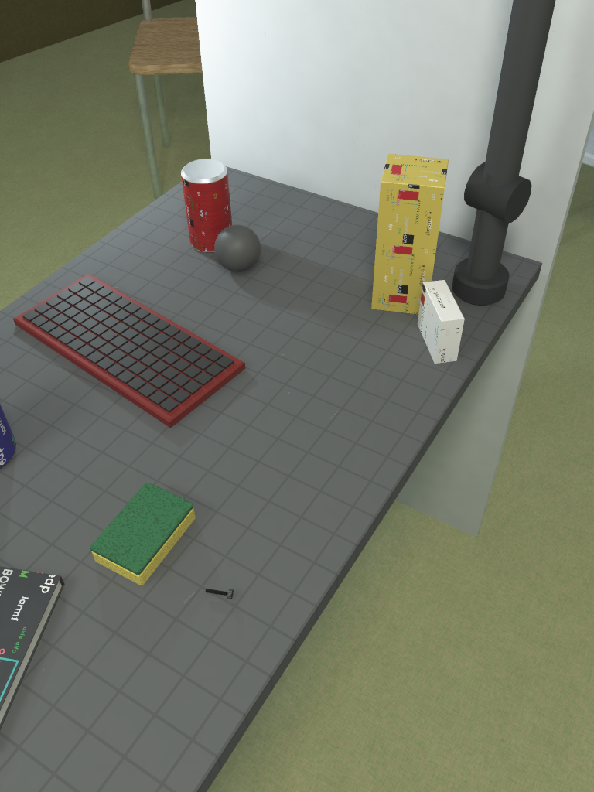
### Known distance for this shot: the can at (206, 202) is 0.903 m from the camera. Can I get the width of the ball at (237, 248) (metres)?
0.054 m

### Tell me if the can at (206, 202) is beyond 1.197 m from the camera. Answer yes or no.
No

